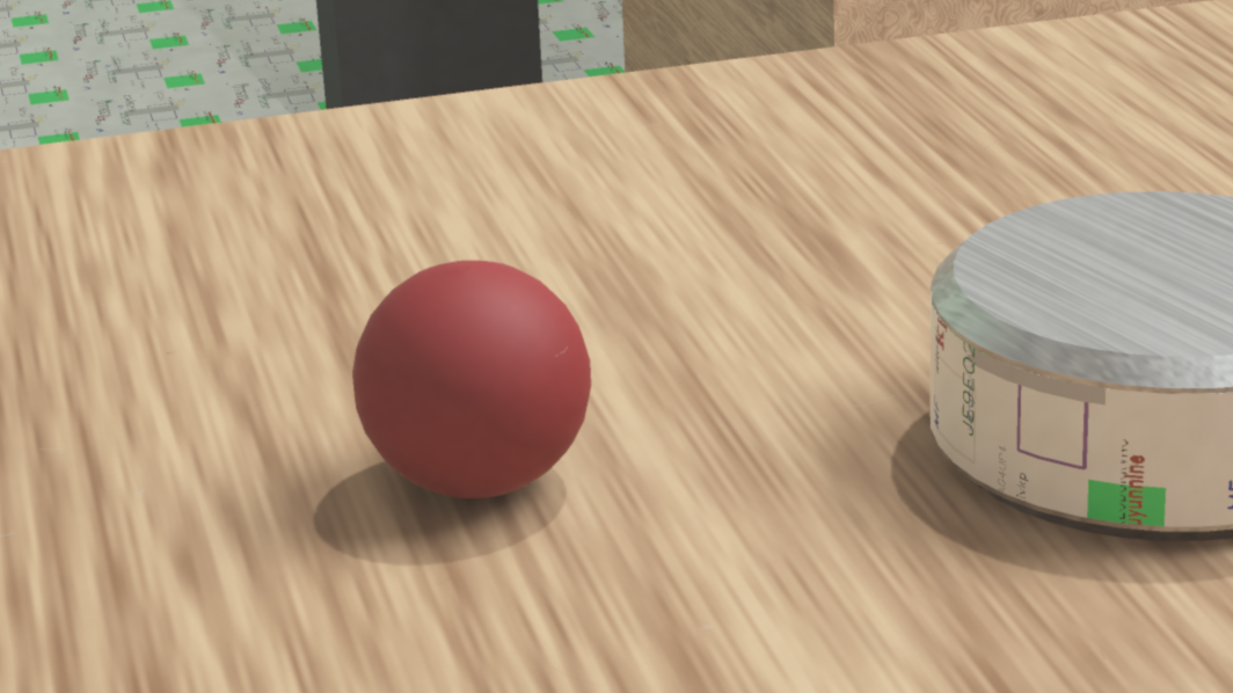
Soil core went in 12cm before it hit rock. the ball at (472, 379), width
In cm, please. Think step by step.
Depth ≈ 48.6 cm
Opposite edges: (385, 299), (558, 459)
Size in pixels = √((558 - 385)² + (459 - 299)²) = 236 px
Focal length ≈ 2750 px
True size = depth × size in pixels / focal length = 48.6 × 236 / 2750 = 4.2 cm
